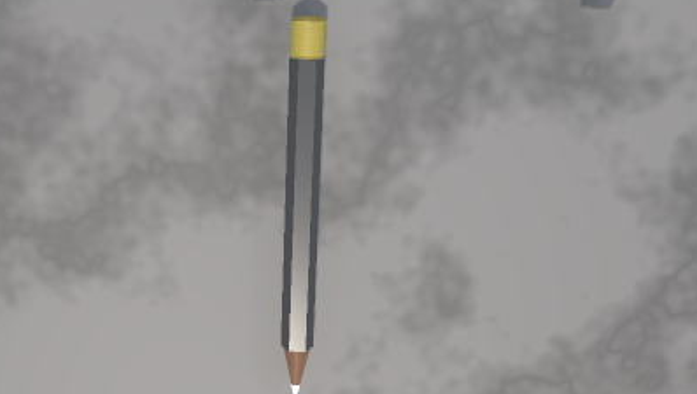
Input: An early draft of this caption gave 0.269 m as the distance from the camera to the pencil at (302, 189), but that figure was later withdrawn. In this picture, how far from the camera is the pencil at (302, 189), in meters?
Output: About 0.226 m.
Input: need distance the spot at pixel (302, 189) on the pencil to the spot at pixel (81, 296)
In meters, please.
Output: About 0.067 m.
